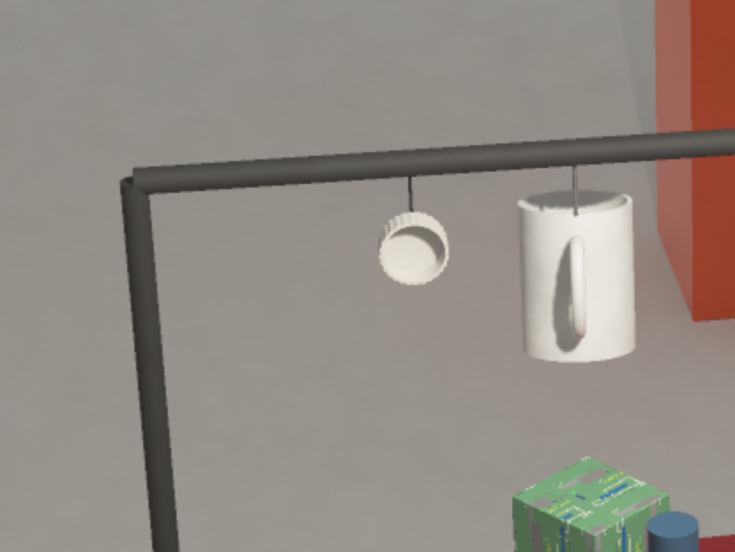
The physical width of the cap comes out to 5 cm.
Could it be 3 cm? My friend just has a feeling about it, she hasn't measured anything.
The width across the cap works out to 5 cm.
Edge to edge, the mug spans 8 cm.
